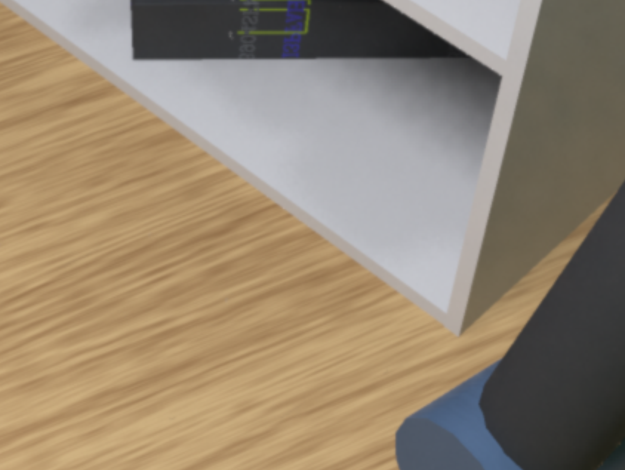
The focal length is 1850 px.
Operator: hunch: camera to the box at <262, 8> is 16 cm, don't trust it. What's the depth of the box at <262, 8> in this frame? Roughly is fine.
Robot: 92 cm.
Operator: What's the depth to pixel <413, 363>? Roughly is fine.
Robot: 85 cm.
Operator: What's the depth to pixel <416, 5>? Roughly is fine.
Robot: 75 cm.
